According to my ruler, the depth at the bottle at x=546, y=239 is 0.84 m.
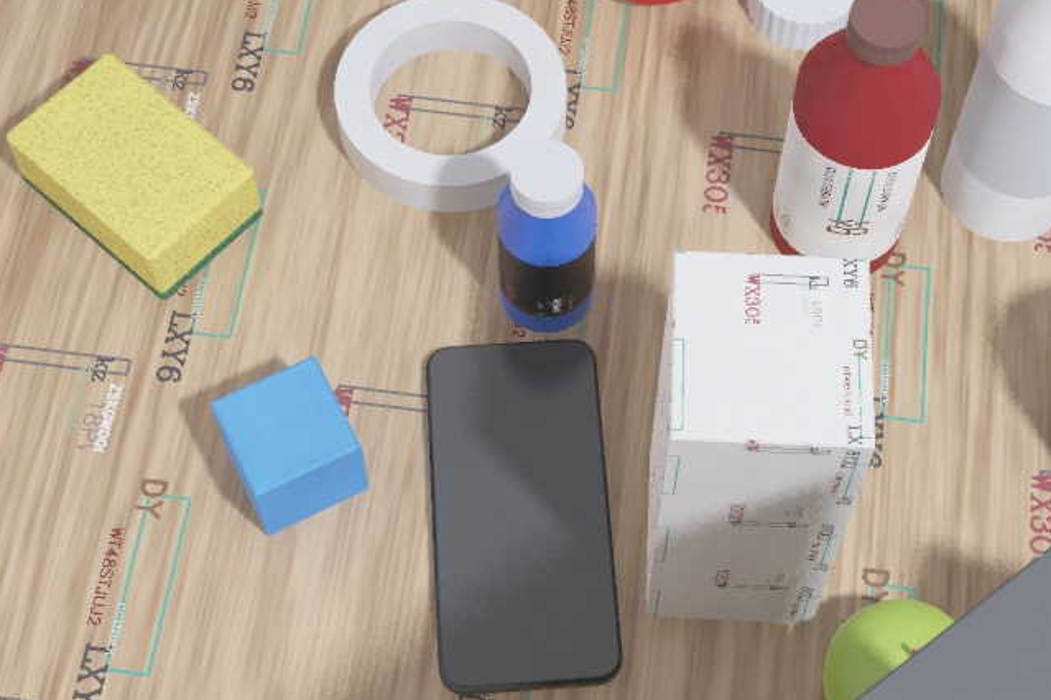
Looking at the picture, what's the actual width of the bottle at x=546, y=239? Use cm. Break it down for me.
Depth = 84.0 cm (given)
Edges: (497, 236), (594, 236)
Span in pixels = 594 - 497 = 97 px
Focal length ≈ 2010 px
Real span = depth × span in pixels / focal length = 84.0 × 97 / 2010 = 4.1 cm
